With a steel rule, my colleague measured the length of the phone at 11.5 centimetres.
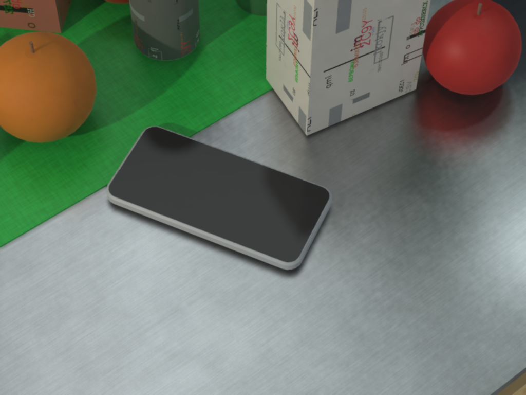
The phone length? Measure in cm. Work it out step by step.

Physical span ≈ 11.5 cm, as given
There's nothing to calculate: the length is 11.5 cm.
